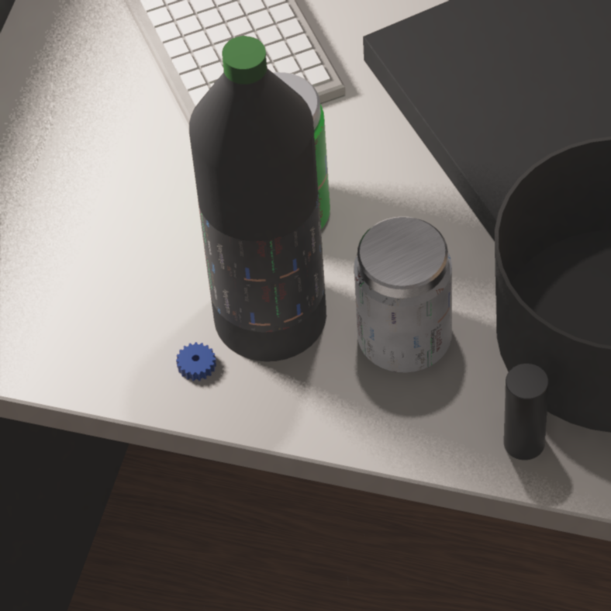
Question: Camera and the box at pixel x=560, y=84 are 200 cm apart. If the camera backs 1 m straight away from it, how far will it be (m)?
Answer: 3 m

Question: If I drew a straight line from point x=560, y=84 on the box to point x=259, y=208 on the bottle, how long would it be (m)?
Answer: 0.36 m

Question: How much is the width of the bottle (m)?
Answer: 0.08 m

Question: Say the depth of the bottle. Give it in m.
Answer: 1.73 m

